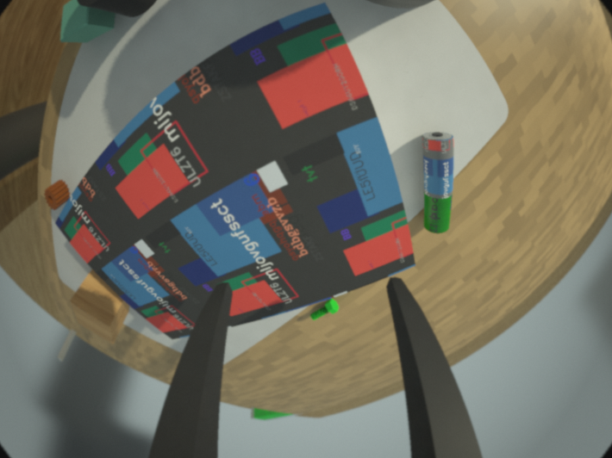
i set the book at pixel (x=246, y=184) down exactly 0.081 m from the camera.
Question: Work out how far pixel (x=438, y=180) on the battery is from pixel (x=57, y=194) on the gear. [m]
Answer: 0.224 m

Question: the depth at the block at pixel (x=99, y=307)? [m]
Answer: 0.119 m

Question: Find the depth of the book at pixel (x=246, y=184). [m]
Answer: 0.081 m

